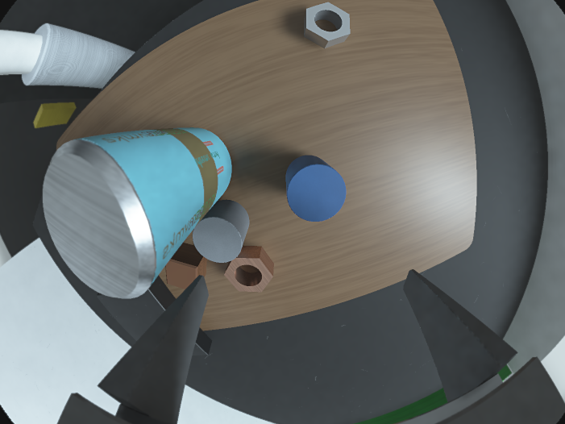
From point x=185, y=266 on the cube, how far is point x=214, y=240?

0.045 meters.

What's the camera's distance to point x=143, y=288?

0.063 meters.

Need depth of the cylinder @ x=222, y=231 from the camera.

0.145 meters.

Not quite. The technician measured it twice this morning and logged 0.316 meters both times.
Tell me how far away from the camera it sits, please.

0.316 meters.

